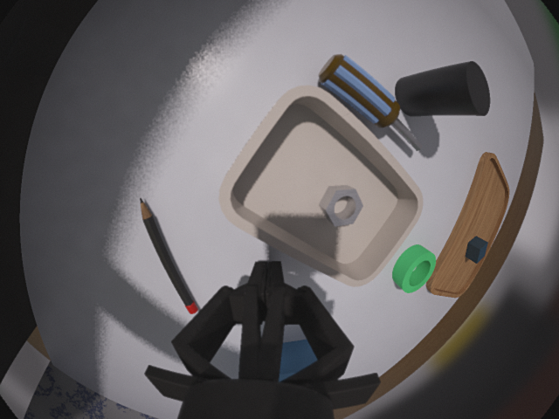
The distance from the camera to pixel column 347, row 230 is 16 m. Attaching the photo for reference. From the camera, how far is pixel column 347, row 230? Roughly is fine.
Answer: 16 m can't be right. It looks like about 16cm.
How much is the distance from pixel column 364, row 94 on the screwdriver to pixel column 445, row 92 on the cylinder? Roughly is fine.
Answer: Roughly 6cm.
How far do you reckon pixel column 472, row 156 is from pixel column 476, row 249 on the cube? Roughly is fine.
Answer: Roughly 13cm.
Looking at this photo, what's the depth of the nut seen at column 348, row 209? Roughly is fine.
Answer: Roughly 15cm.
